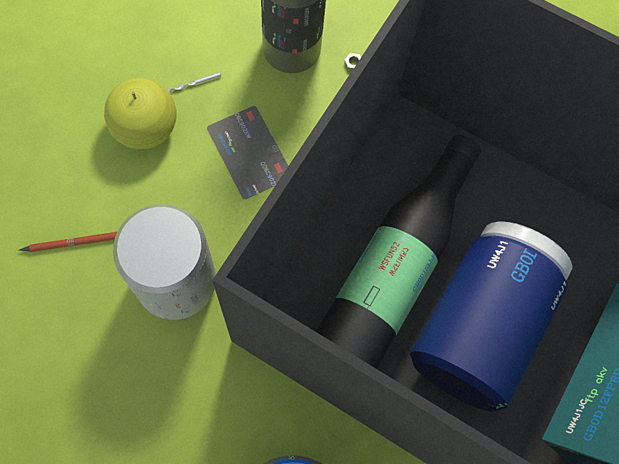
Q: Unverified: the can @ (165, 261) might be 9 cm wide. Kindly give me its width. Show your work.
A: Depth ~ 61.6 cm
Opposite edges: (126, 282), (206, 242)
Size in pixels = sqrt((206 - 126)**2 + (282 - 242)**2) = 89 px
Focal length ~ 790 px
True size = depth * size in pixels / focal length = 61.6 * 89 / 790 = 6.9 cm
